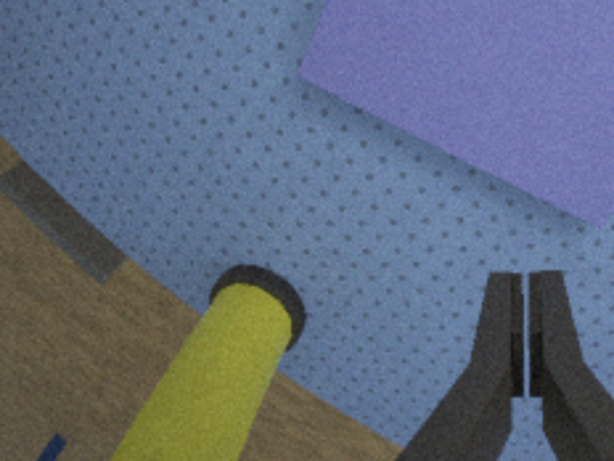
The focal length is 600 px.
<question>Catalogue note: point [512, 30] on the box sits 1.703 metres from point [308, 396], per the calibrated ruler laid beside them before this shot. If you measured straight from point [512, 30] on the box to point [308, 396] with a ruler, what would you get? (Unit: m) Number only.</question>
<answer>1.703</answer>
